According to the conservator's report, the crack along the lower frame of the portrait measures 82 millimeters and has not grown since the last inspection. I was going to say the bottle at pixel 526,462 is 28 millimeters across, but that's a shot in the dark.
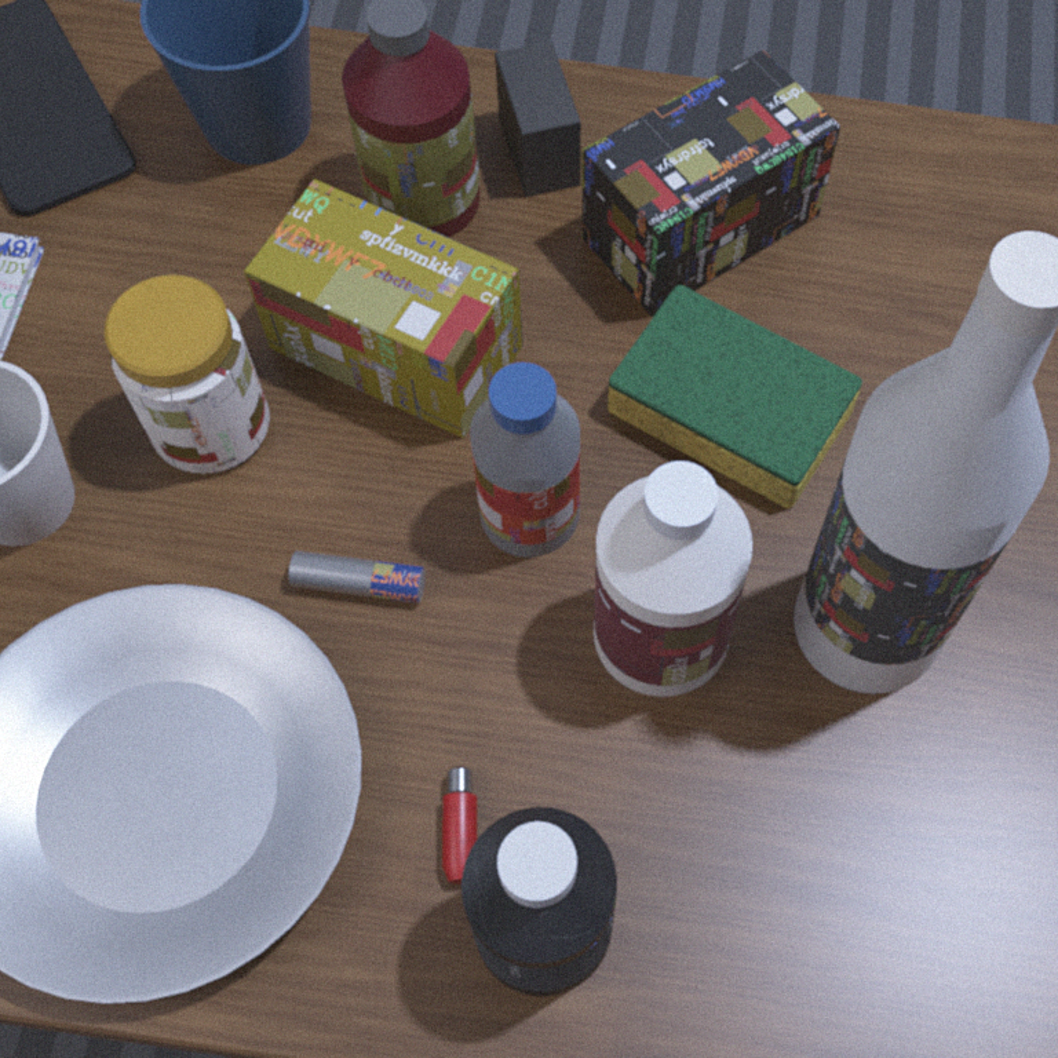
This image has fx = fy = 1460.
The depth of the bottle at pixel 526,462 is 667 millimeters.
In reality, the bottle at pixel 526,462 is 49 millimeters wide.
